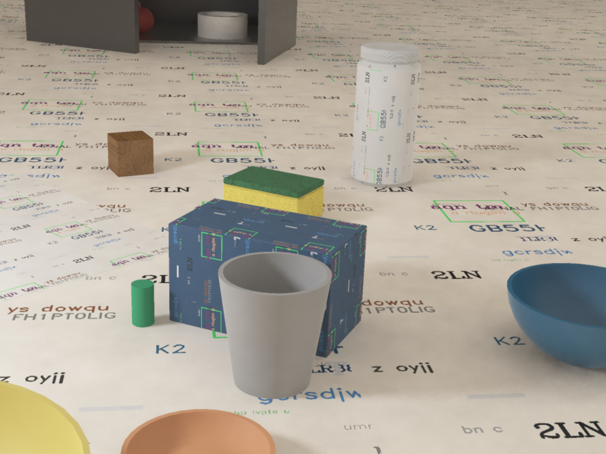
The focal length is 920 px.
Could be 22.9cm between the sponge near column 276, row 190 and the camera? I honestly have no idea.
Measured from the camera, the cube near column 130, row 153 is 103cm away.
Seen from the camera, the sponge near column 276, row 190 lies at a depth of 88.6cm.
